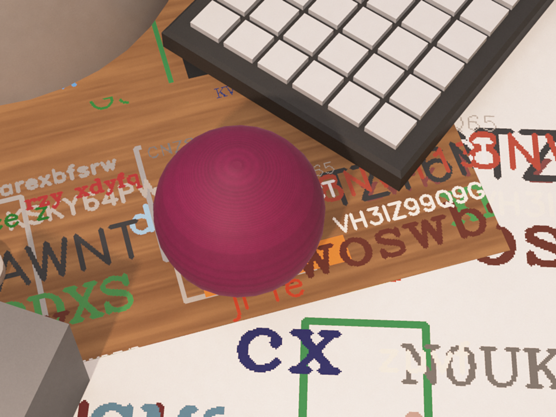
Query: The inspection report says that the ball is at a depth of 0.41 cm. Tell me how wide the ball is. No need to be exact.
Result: 0.06 metres.
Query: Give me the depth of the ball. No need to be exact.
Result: I think there's been a mix-up: it looks like 0.41 metres, not 0.41 cm.
